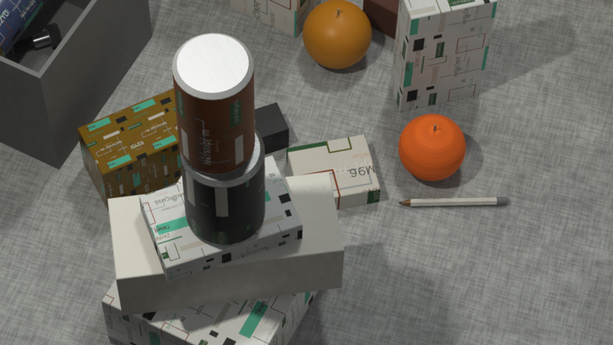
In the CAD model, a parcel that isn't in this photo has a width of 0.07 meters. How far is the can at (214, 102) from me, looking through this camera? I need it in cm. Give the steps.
Real size ≈ 6.5 cm
Endpoints: (176, 107), (254, 100)
Apparent size = √((254 − 176)² + (107 − 100)²) = 78 px
Focal length ≈ 1620 px
Distance = focal length × real size / apparent size = 1620 × 6.5 / 78 = 135.0 cm
